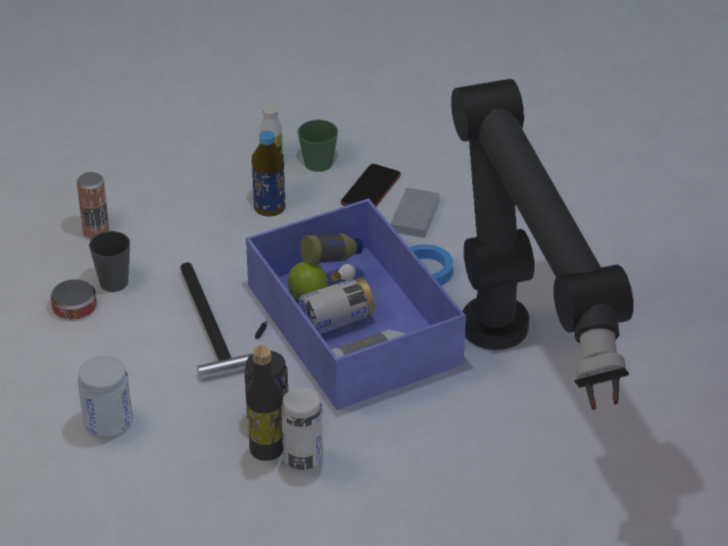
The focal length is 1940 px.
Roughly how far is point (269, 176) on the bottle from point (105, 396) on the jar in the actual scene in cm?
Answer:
67 cm
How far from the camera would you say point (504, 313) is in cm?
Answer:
355 cm
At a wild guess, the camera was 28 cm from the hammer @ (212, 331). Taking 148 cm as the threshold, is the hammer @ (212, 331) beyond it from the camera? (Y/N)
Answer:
Y
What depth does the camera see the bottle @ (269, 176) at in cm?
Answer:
381 cm
